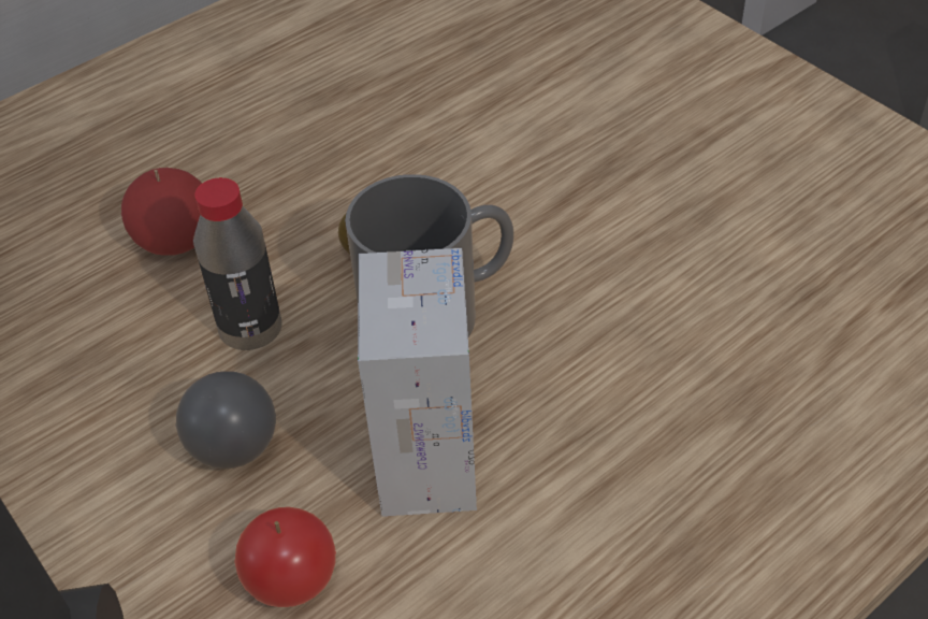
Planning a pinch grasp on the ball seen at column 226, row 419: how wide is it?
6.4cm
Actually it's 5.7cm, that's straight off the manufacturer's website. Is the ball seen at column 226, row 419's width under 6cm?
yes
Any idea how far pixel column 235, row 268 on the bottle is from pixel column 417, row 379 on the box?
18.5cm
